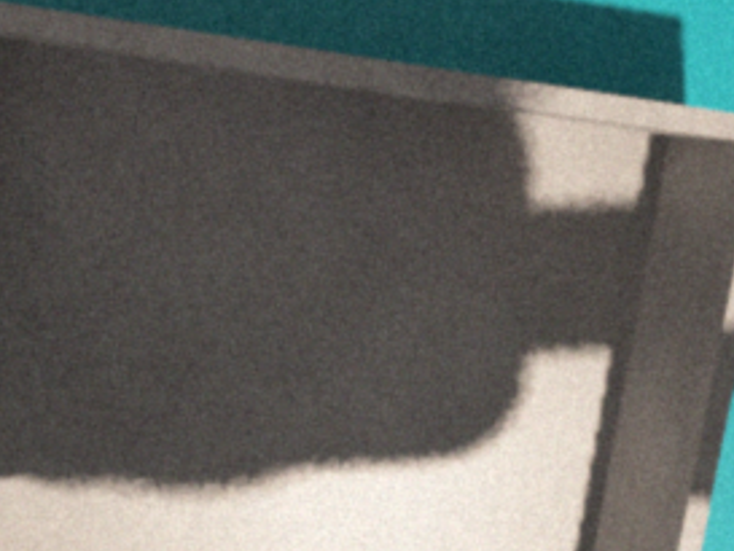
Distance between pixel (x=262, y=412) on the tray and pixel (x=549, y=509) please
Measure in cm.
The distance is about 4.5 centimeters.
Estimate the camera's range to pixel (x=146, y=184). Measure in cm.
That's 16 centimeters.
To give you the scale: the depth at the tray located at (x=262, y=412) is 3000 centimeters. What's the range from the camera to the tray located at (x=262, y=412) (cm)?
About 16.6 centimeters, going by the photo. Is 3000 centimeters a typo?
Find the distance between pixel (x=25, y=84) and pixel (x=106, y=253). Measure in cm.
Approximately 2.4 centimeters.
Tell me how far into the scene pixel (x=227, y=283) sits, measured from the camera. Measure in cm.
Around 16.3 centimeters.
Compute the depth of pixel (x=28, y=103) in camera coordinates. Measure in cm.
Roughly 15.7 centimeters.
